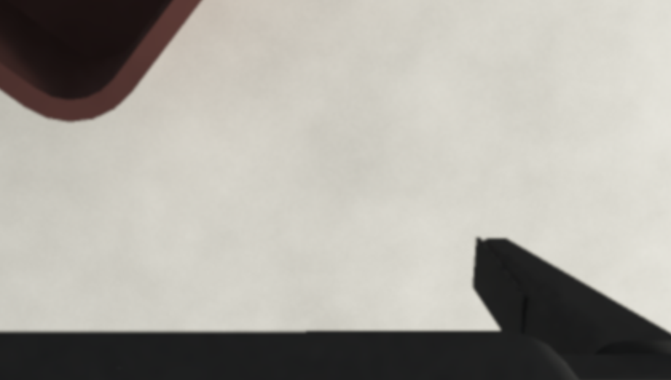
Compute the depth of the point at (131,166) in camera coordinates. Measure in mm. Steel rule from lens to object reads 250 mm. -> The depth is 250 mm.
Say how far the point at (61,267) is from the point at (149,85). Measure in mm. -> Straight line: 66 mm.
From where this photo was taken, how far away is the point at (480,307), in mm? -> Depth: 283 mm.
